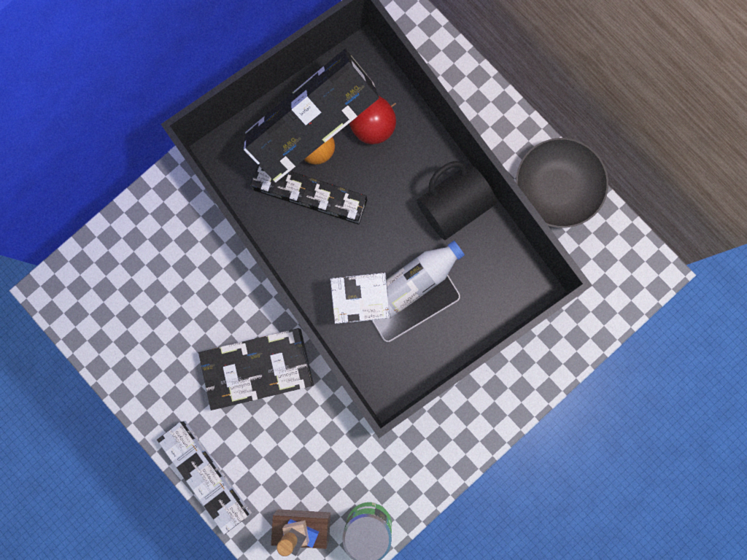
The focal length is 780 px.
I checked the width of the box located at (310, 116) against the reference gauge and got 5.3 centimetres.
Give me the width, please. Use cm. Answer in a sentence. The box located at (310, 116) measures 5.3 cm across.
